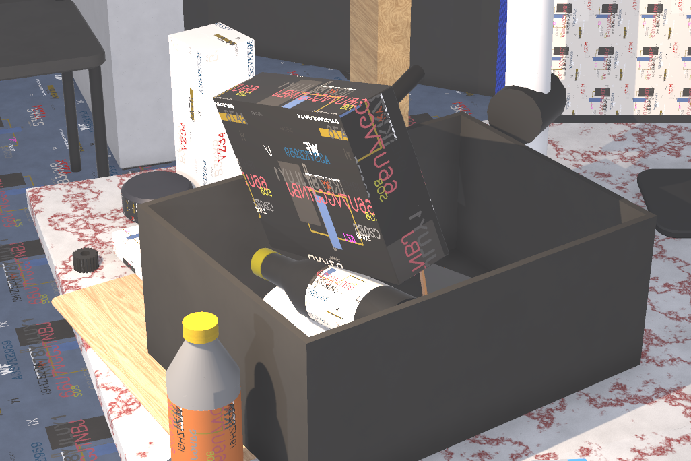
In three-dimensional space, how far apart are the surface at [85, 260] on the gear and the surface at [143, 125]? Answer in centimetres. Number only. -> 216
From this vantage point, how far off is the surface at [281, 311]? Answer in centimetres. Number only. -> 146
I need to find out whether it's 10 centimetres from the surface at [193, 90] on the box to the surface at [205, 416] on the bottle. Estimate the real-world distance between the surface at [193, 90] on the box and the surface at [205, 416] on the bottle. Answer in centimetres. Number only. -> 58
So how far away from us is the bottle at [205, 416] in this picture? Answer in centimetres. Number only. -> 125
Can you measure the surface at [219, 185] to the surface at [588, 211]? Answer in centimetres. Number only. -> 37
